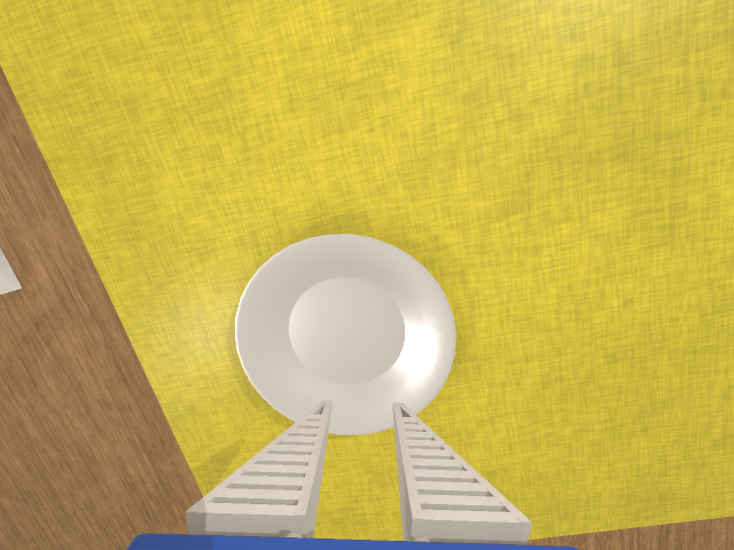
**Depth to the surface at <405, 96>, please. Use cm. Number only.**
23.1

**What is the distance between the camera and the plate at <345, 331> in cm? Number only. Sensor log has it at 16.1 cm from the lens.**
16.1

